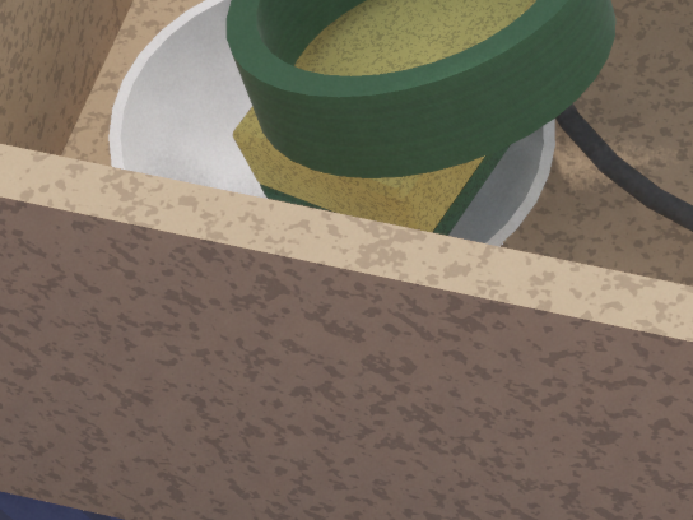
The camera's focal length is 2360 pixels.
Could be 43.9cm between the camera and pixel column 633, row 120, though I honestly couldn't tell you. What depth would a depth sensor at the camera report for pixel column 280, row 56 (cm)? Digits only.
58.7
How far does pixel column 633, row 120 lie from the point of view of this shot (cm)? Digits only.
66.2
